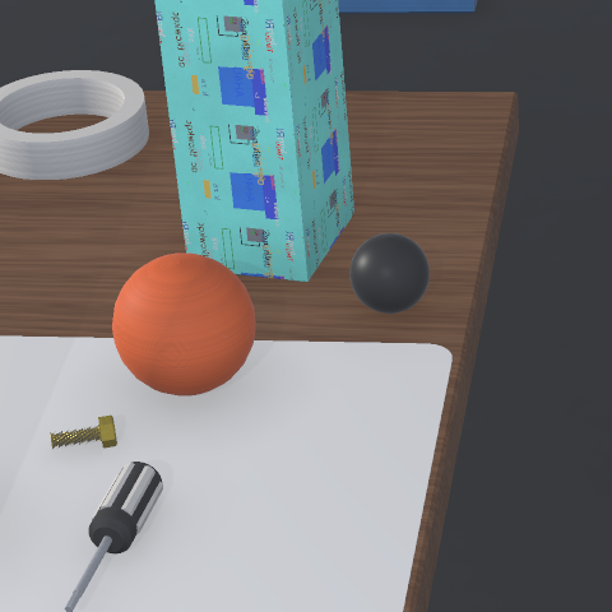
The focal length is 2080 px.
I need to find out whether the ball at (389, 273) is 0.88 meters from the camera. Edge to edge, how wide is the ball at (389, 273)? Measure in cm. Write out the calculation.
Depth ≈ 102.1 cm
Opposite edges: (349, 273), (429, 273)
Size in pixels = 429 − 349 = 80 px
Physical size = depth × size in pixels / focal length = 102.1 × 80 / 2080 = 3.9 cm
